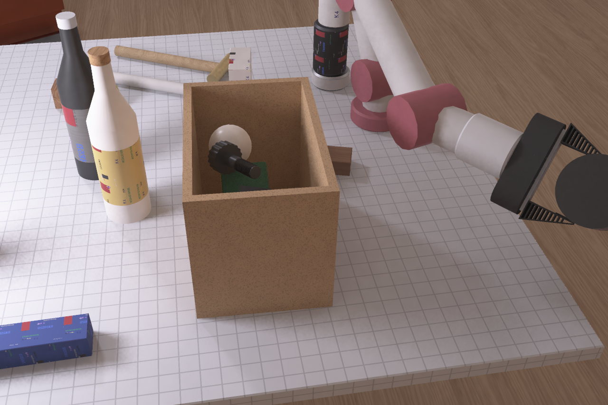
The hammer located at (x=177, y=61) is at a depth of 155.1 centimeters.
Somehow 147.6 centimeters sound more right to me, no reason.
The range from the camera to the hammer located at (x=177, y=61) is 155.1 centimeters.
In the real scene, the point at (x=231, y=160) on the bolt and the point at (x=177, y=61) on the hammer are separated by 65.6 centimeters, point to point.
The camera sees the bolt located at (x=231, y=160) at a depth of 97.9 centimeters.
